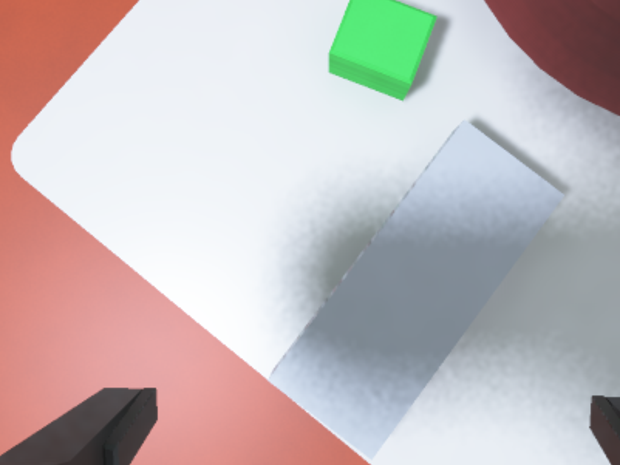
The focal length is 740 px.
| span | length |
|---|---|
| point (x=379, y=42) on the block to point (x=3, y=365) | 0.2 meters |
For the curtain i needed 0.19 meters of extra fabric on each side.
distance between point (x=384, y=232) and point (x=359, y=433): 0.08 meters
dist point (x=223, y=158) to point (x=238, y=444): 0.12 meters
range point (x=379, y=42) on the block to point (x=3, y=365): 0.2 meters
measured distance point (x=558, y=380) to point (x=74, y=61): 0.25 meters
